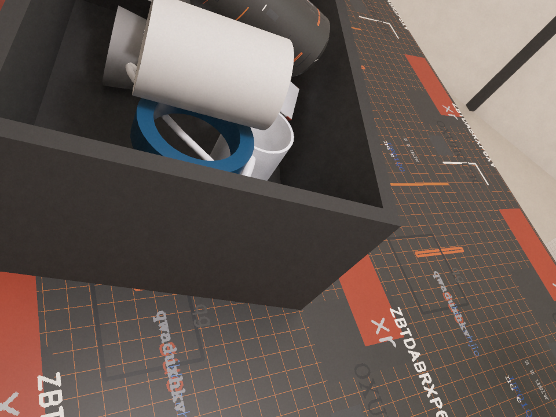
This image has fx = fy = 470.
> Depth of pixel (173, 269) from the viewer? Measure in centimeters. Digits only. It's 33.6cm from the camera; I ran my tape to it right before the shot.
33.6
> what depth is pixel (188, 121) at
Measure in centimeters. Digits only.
47.6
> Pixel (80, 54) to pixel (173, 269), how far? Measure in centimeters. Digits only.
26.4
